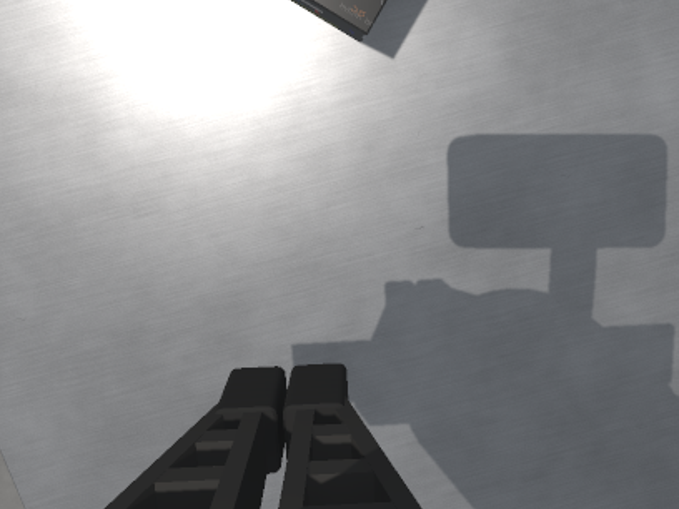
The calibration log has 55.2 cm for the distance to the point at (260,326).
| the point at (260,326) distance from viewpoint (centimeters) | 55.2 |
